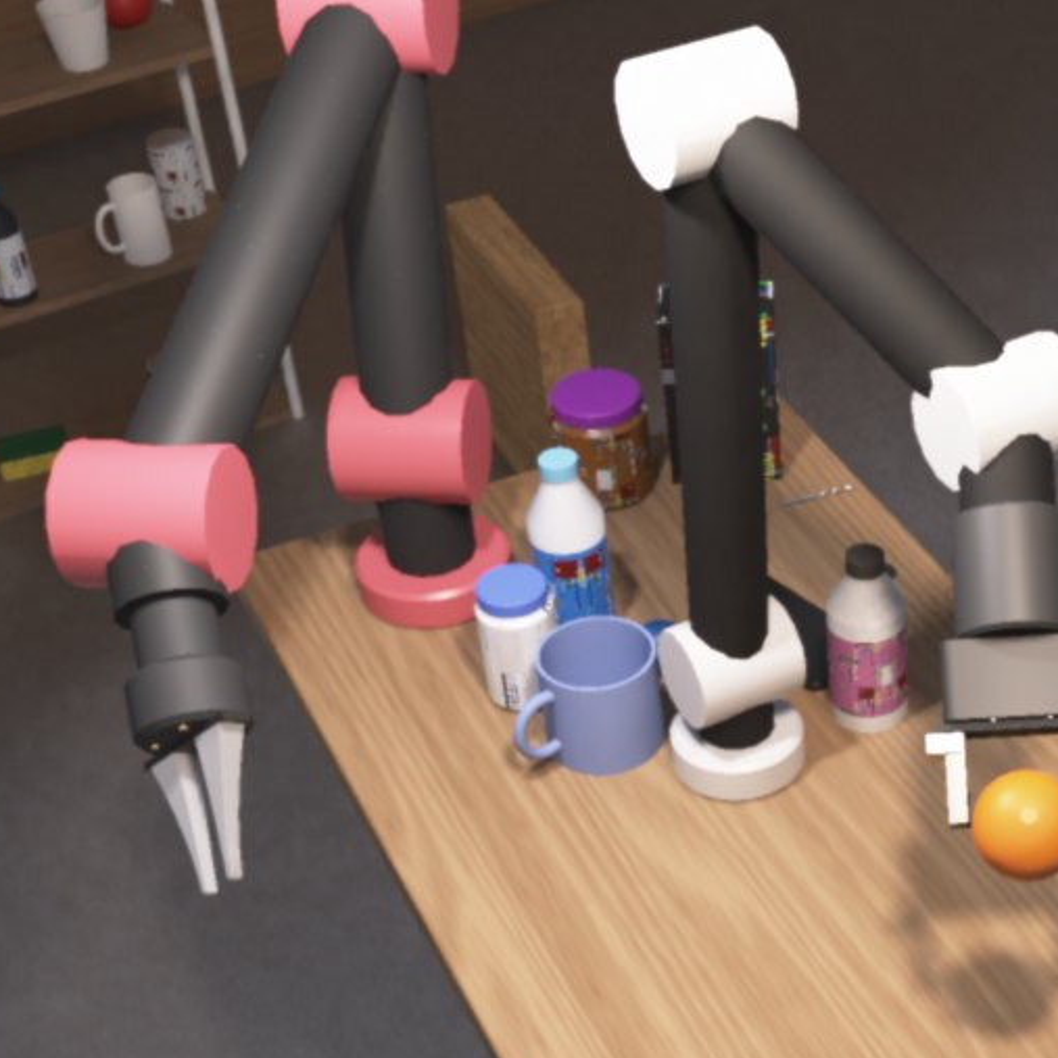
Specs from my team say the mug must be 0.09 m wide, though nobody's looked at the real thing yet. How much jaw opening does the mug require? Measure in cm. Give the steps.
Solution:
Depth ≈ 175.6 cm
Edges: (539, 677), (663, 714)
Size in the image = √((663 − 539)² + (714 − 677)²) = 129 px
Focal length ≈ 2330 px
Physical size = depth × size in the image ÷ focal length = 175.6 × 129 ÷ 2330 = 9.7 cm
